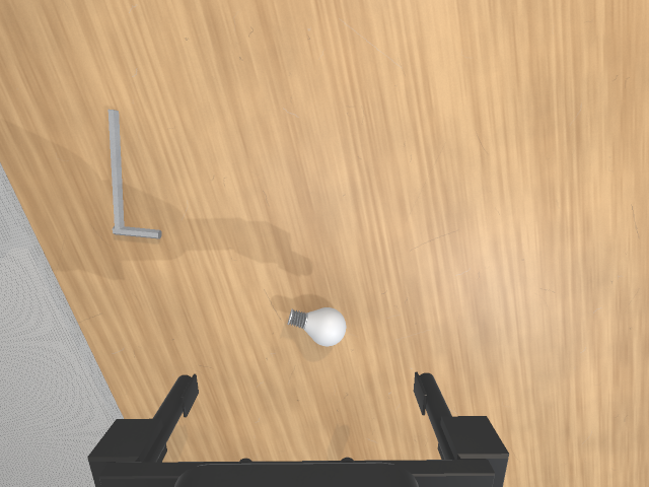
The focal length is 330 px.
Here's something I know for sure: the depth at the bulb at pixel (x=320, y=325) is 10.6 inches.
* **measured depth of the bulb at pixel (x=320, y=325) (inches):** 10.6
